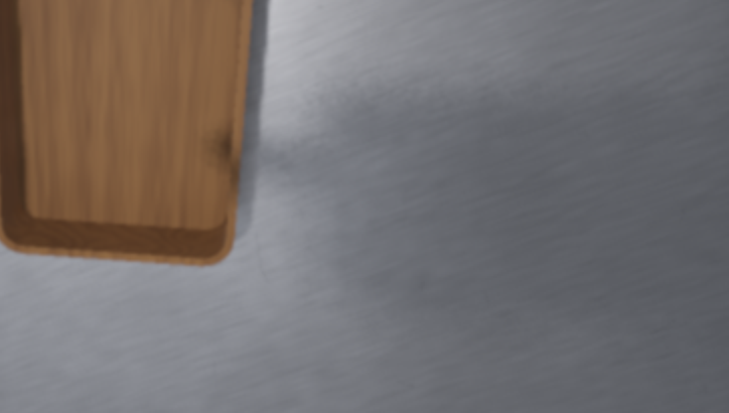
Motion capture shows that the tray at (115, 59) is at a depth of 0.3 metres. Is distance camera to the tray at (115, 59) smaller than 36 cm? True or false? True.
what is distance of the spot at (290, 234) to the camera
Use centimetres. Around 33.9 cm.
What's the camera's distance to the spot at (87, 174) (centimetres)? Around 31.5 cm.
